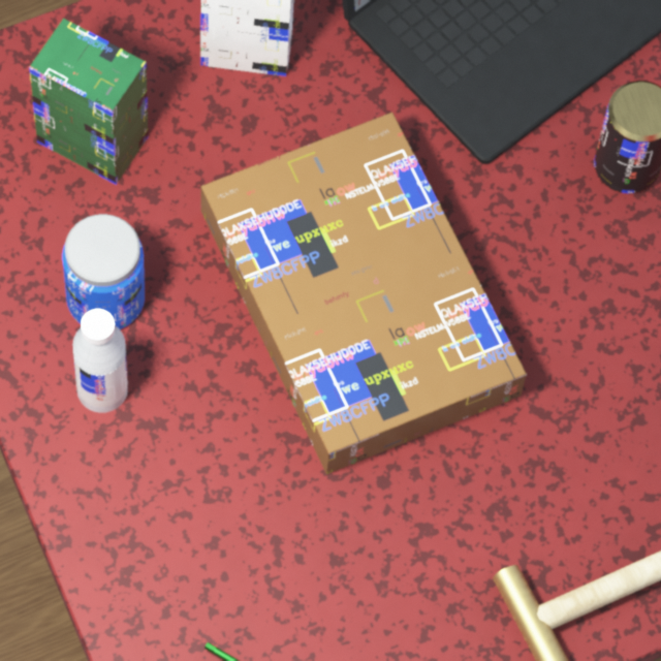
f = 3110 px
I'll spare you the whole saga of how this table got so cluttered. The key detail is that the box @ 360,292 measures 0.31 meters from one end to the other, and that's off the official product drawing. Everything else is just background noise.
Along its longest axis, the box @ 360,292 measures 0.31 meters.
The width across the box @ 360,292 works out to 0.21 meters.
